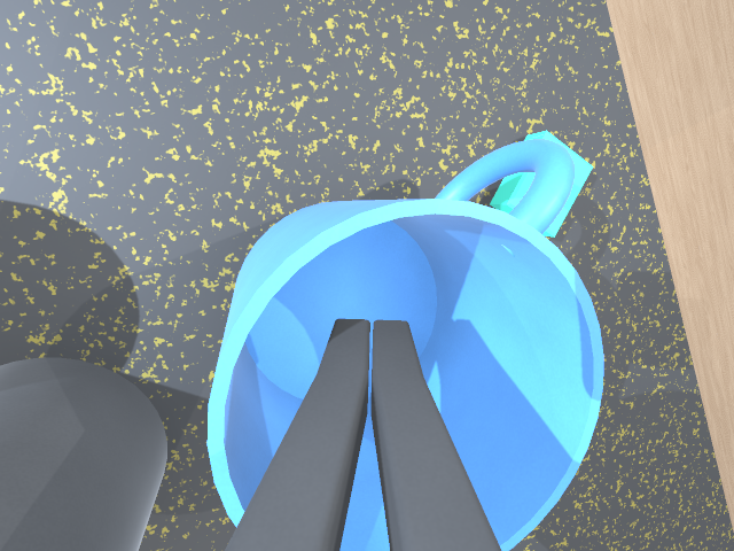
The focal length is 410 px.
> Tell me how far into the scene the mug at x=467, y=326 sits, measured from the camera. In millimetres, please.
I'd estimate 161 mm.
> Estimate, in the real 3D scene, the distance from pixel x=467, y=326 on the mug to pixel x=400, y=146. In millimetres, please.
It's about 80 mm.
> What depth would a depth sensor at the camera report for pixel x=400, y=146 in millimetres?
Its depth is about 176 mm.
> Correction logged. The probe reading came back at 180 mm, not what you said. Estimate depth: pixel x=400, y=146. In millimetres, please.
The depth is 180 mm.
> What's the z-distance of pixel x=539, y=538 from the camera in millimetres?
The depth is 240 mm.
